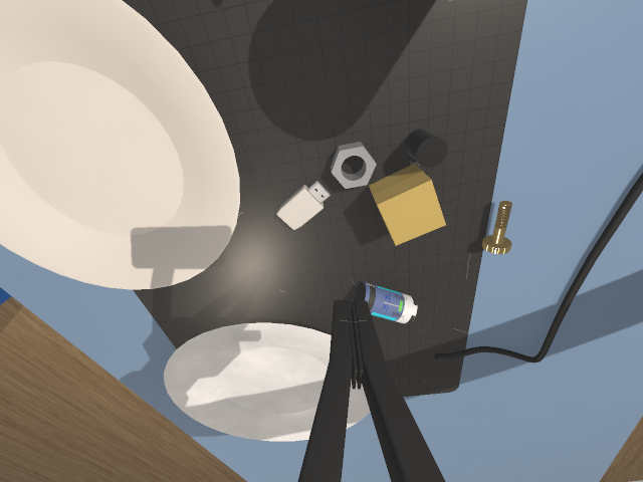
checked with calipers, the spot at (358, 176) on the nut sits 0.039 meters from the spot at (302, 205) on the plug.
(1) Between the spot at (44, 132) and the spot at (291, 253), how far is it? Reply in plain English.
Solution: The distance from the spot at (291, 253) to the spot at (44, 132) is 0.16 meters.
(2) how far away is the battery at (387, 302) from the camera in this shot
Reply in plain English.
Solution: The range from the camera to the battery at (387, 302) is 0.202 meters.
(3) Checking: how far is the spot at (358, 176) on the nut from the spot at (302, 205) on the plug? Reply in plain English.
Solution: Taking depth into account, the spot at (358, 176) on the nut and the spot at (302, 205) on the plug are 0.039 meters apart.
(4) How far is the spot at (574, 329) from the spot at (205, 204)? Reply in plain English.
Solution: From the spot at (574, 329) to the spot at (205, 204) it is 0.335 meters.
